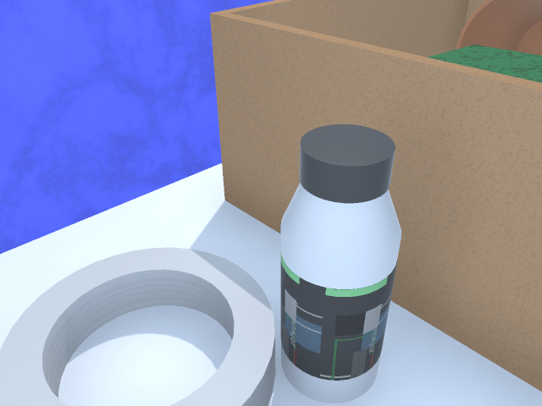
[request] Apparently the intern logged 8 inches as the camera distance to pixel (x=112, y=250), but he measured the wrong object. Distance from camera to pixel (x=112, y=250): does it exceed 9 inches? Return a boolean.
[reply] true
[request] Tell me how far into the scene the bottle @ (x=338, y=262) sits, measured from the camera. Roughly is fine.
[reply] The camera is separated from the bottle @ (x=338, y=262) by 6 inches.
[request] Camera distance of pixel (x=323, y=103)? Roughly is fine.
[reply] Pixel (x=323, y=103) sits 9 inches from the camera.
